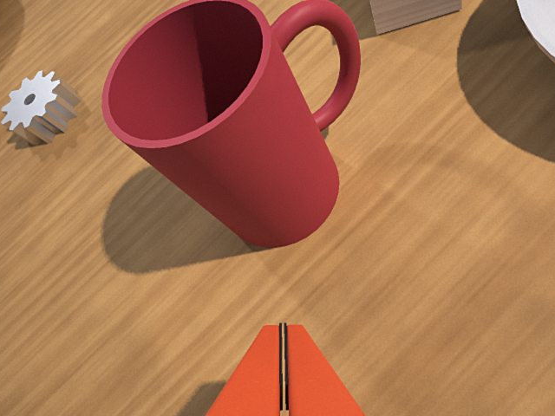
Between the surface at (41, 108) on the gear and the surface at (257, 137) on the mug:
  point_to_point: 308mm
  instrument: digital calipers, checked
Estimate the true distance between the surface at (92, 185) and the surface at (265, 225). 201mm
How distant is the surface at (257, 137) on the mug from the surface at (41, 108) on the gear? 308mm
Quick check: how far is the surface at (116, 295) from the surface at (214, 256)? 83mm
